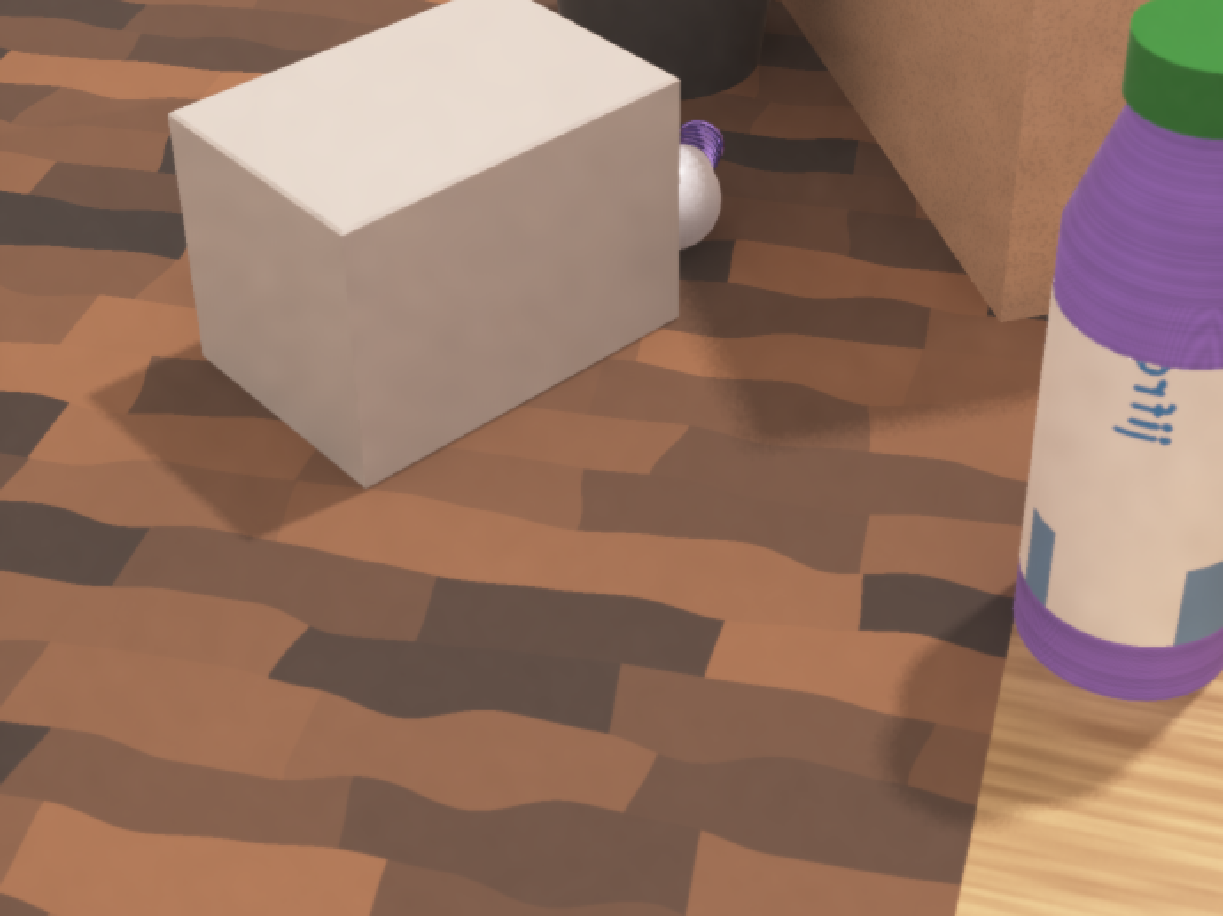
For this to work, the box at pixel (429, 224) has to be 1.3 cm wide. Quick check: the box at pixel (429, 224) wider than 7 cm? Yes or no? Yes.
